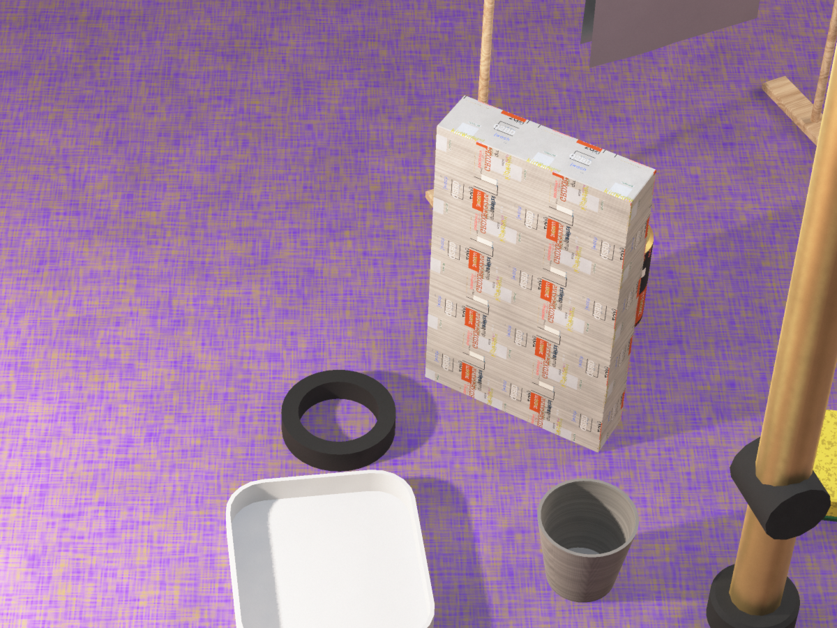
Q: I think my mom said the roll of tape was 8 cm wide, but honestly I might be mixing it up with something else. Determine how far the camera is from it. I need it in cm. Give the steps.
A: True size ≈ 10.6 cm
Opposite edges: (281, 420), (395, 420)
Size in the image = 395 - 281 = 114 px
Focal length ≈ 2200 px
Depth = focal length · true size / size in the image = 2200 · 10.6 / 114 = 204.6 cm
